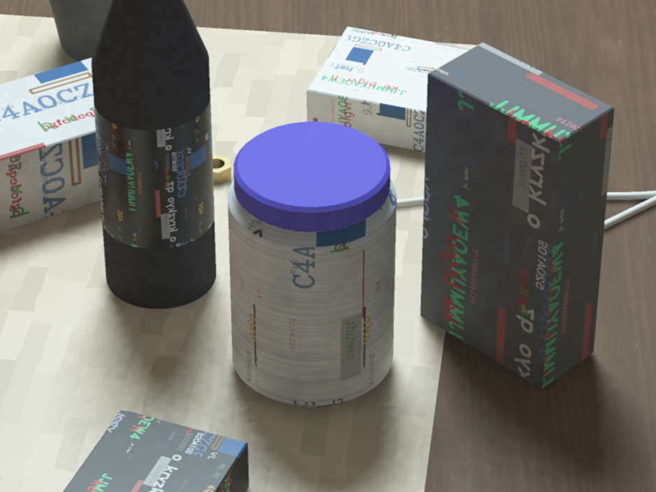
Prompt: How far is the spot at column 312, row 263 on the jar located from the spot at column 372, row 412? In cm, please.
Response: 10

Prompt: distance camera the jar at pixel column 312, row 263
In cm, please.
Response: 115.8

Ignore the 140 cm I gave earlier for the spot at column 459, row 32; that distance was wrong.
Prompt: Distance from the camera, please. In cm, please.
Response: 150.7

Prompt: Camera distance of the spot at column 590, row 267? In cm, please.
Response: 121.3

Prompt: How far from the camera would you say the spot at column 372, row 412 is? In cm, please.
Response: 121.7

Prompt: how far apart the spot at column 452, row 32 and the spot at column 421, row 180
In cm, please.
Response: 16.2

